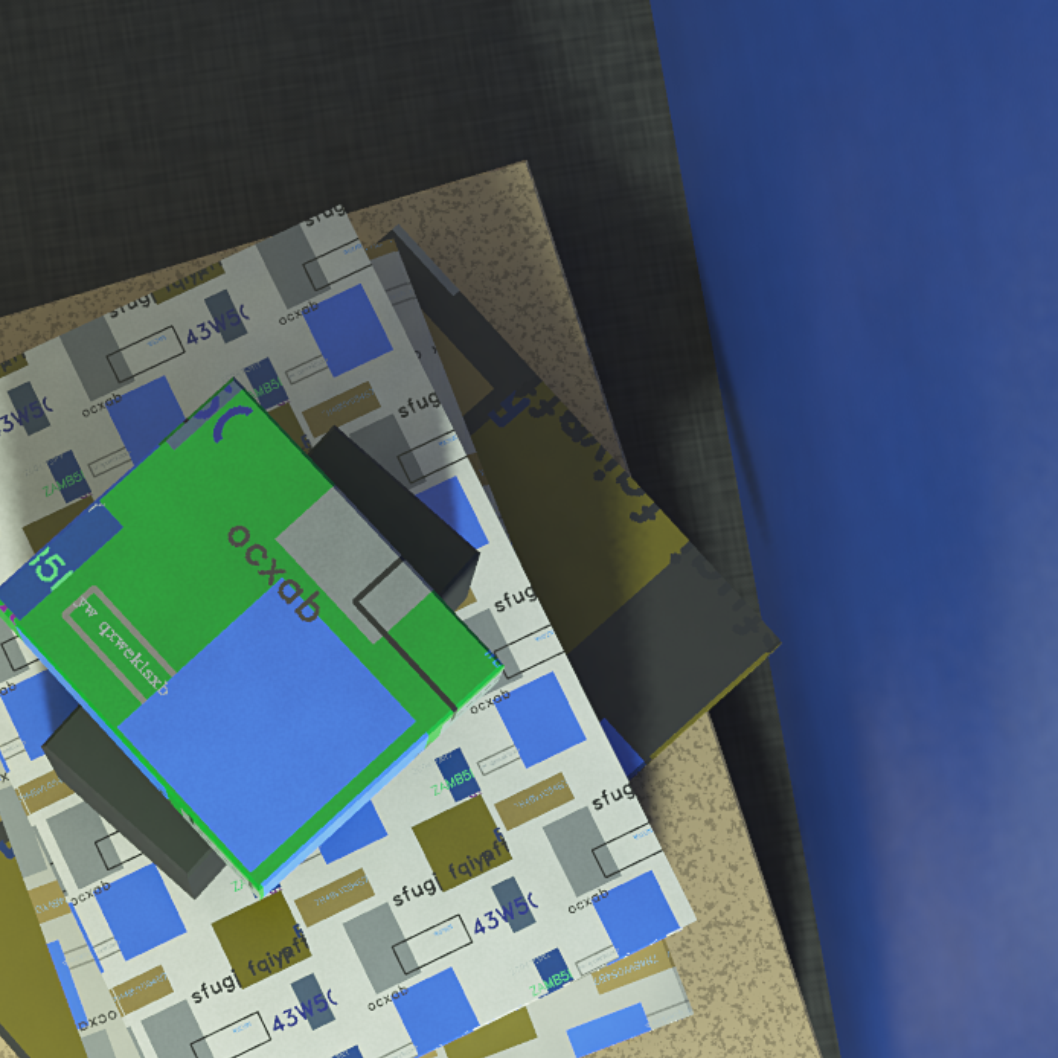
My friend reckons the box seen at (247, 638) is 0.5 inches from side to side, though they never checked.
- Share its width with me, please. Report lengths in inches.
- 3.4 inches
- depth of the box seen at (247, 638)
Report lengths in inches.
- 31.5 inches
